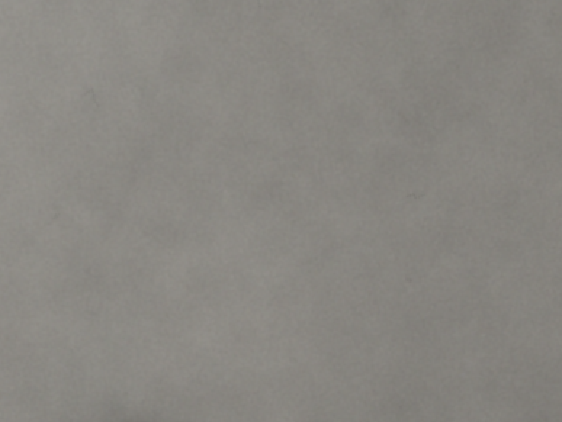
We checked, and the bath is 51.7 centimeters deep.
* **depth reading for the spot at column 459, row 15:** 11.3 centimeters
